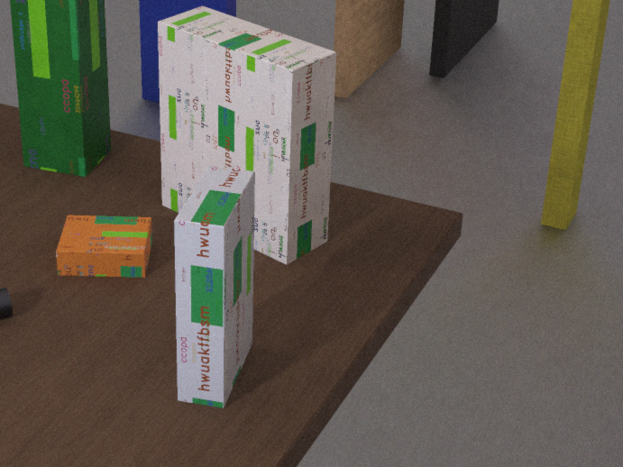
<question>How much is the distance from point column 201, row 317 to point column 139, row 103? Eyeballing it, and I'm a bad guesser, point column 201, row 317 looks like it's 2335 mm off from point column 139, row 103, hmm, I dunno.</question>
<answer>I'd say 2767 mm.</answer>
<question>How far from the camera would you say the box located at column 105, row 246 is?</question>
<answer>It's 1201 mm away.</answer>
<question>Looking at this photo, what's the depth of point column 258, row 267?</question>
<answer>Point column 258, row 267 sits about 1231 mm away.</answer>
